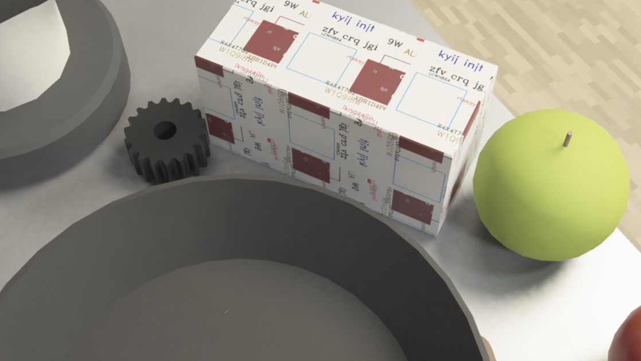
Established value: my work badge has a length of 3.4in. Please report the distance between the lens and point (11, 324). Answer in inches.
16.4in.
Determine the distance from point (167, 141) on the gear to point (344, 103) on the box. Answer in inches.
4.4in.
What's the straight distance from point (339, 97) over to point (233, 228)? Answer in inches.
3.5in.
